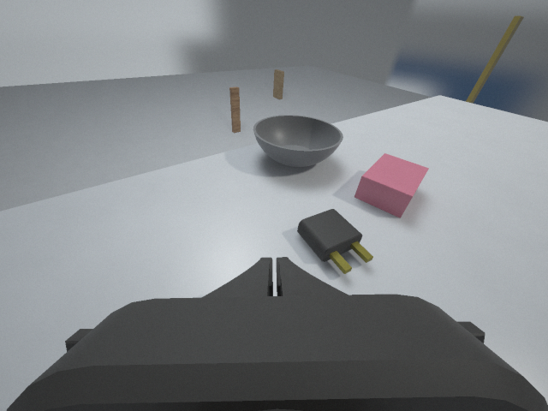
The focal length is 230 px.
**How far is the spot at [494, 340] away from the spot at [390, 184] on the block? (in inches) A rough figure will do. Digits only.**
5

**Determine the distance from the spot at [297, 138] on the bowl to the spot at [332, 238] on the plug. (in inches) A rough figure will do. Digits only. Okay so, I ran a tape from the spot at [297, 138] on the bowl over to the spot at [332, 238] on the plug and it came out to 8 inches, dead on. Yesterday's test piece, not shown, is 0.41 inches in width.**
8

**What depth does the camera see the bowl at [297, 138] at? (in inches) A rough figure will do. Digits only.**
13

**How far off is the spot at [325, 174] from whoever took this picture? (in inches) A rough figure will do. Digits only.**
11

